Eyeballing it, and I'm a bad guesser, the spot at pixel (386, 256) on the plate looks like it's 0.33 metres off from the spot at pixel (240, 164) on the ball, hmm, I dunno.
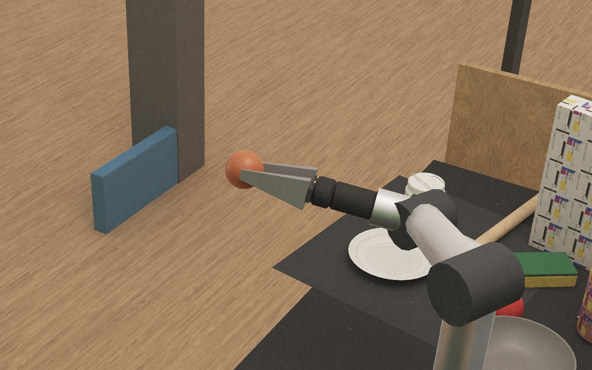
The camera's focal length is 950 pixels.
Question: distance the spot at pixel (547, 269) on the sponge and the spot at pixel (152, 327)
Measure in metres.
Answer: My estimate is 1.48 metres.

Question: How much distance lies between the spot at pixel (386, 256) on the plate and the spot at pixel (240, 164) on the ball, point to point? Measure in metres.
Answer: Close to 0.46 metres.

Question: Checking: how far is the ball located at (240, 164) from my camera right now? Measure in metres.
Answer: Approximately 1.36 metres.

